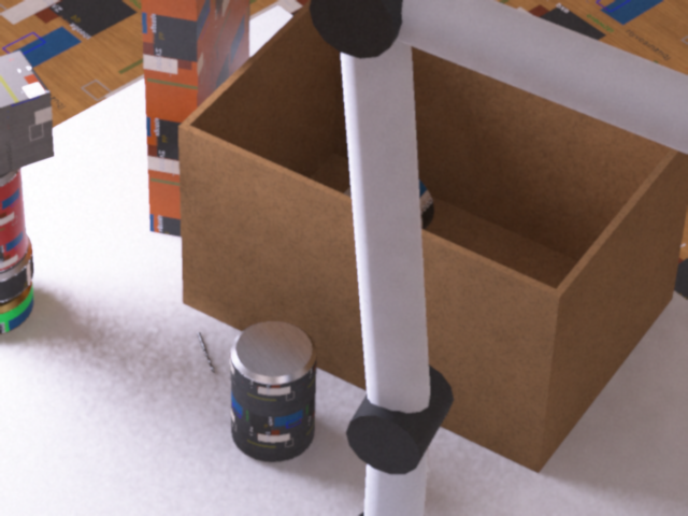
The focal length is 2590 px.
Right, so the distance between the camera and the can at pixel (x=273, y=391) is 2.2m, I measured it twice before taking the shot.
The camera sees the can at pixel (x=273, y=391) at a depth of 2.2m.
